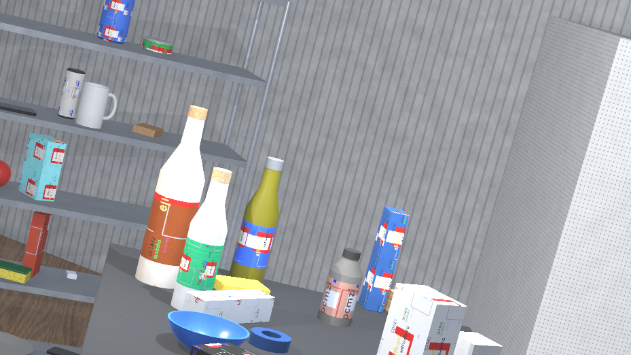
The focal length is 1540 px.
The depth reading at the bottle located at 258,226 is 267 centimetres.
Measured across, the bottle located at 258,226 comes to 6 centimetres.
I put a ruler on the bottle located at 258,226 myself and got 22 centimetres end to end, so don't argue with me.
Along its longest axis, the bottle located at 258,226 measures 22 centimetres.
